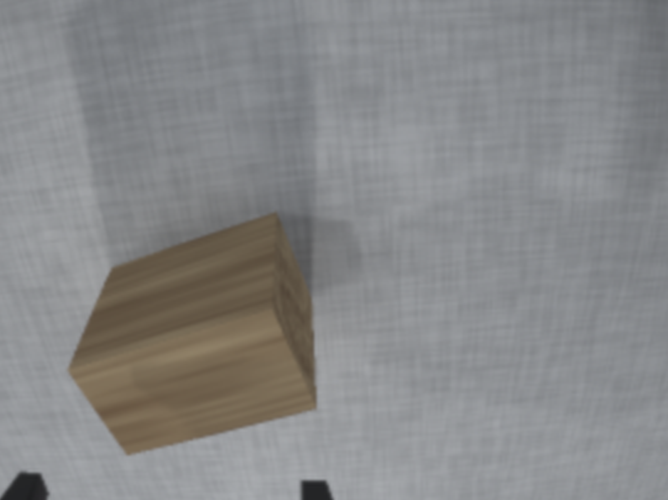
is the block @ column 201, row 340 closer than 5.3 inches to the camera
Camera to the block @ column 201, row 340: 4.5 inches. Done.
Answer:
Yes.
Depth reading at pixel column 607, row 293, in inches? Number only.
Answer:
6.3
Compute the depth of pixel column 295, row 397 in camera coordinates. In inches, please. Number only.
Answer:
4.8
